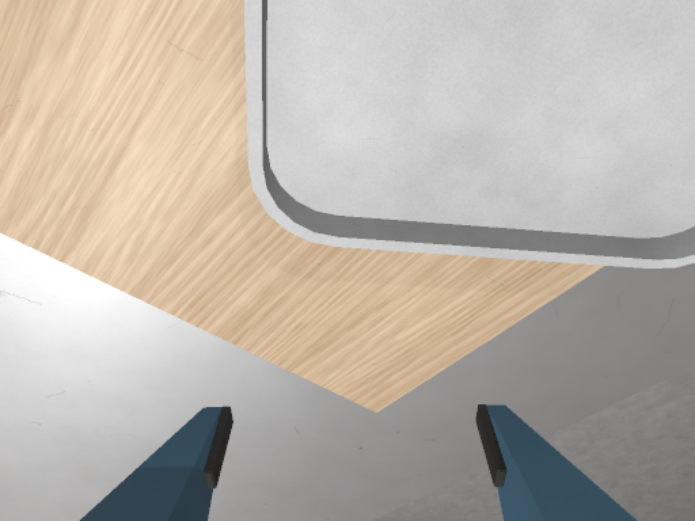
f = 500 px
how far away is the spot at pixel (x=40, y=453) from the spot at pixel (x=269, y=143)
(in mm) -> 281 mm
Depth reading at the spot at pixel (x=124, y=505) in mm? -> 104 mm
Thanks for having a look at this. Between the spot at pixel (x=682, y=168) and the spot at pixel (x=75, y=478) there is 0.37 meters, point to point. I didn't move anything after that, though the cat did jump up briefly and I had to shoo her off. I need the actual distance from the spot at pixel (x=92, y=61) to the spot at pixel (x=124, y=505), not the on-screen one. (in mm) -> 124 mm
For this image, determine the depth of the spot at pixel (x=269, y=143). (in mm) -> 166 mm
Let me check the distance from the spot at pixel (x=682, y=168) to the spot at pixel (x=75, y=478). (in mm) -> 370 mm
